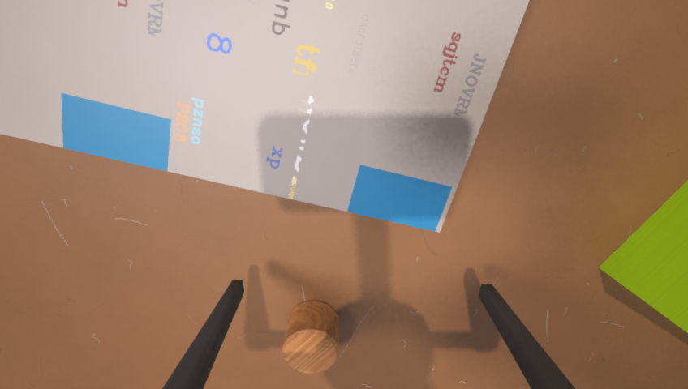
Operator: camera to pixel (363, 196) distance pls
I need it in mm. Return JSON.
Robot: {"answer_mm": 126}
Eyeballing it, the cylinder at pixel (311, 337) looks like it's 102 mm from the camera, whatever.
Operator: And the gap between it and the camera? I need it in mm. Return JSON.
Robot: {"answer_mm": 149}
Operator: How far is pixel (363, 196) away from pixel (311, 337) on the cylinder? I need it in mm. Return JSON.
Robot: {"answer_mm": 71}
